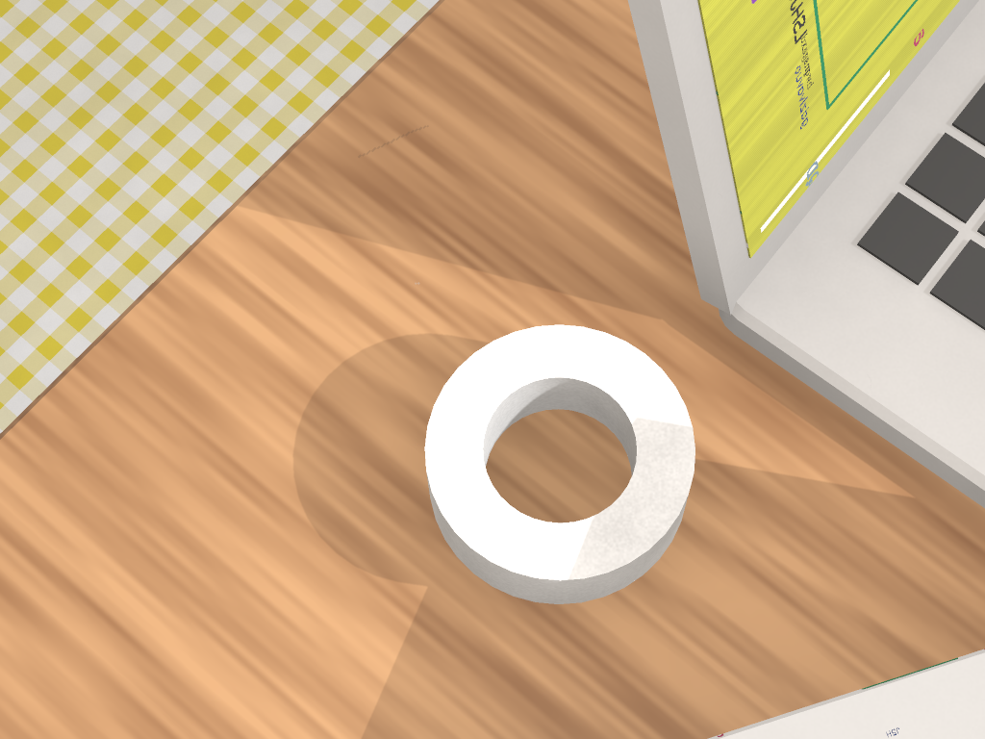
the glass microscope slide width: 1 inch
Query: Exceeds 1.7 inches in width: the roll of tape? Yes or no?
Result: Yes
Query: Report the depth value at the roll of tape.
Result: 15.7 inches
